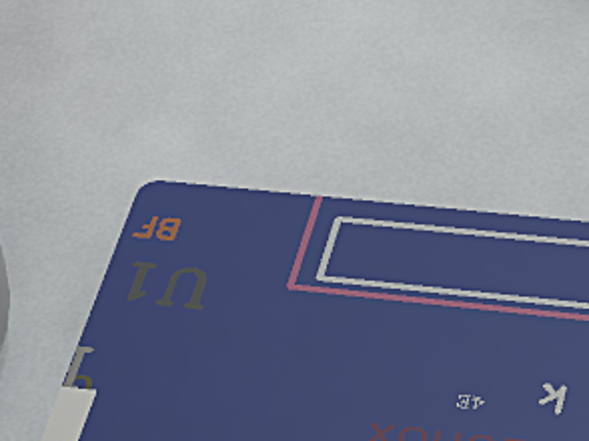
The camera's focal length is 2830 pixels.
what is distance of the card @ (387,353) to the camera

39.6 centimetres

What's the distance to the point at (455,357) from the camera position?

39.4 centimetres

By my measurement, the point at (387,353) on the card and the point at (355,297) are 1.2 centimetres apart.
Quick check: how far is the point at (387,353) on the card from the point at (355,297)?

1.2 centimetres

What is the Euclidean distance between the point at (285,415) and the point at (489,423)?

2.8 centimetres

